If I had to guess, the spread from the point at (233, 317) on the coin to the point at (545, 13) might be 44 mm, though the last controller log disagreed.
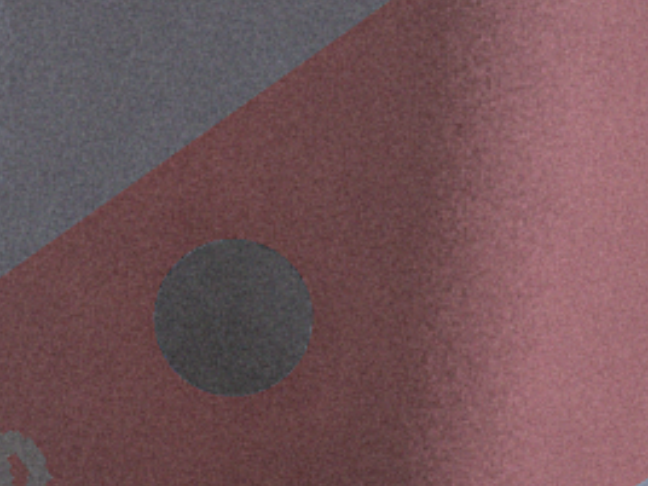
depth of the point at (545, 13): 109 mm
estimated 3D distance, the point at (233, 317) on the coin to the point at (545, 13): 57 mm
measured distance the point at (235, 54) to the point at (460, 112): 31 mm
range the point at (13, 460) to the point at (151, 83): 55 mm
